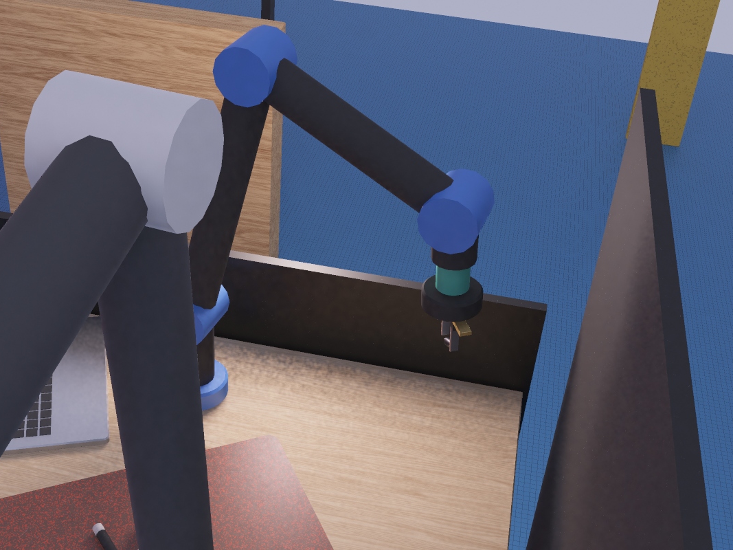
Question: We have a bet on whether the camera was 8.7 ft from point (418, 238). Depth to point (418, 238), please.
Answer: Roughly 11.6 ft.

